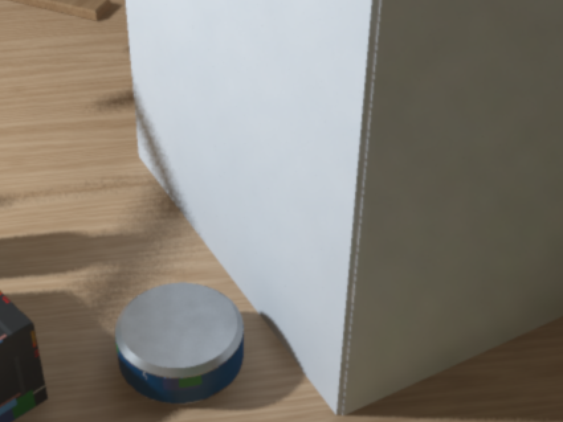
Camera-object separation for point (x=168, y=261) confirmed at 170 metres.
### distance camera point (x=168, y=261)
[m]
About 0.788 metres, going by the photo. Is 170 metres a typo?

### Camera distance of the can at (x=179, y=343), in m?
approx. 0.679 metres

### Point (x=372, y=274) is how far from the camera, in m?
approx. 0.607 metres

